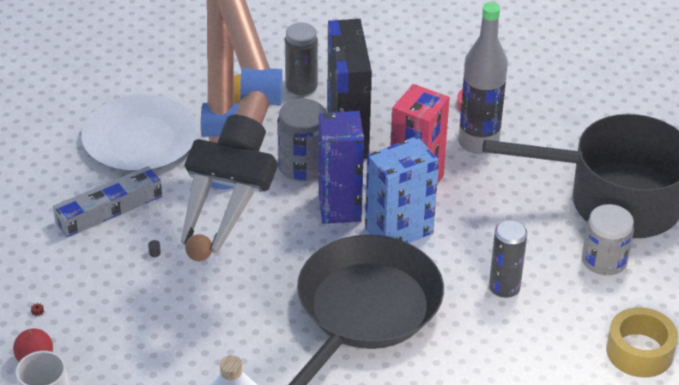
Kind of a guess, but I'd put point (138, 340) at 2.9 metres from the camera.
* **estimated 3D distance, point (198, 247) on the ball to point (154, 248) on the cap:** 0.25 metres
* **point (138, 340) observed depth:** 2.54 metres
